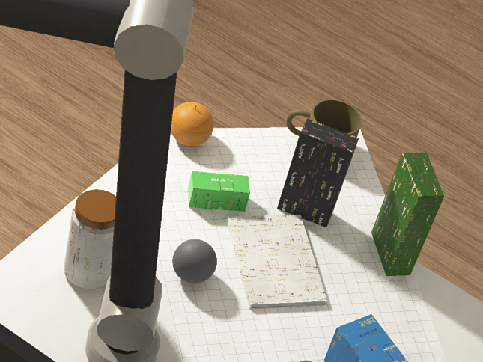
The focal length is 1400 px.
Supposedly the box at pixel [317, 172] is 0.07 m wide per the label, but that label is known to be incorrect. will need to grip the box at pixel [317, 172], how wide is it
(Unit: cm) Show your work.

Depth ≈ 216.4 cm
Endpoints: (290, 163), (343, 182)
Apparent size = sqrt((343 - 290)^2 + (182 - 163)^2) = 56 px
True size = depth * apparent size / focal length = 216.4 * 56 / 1400 = 8.7 cm
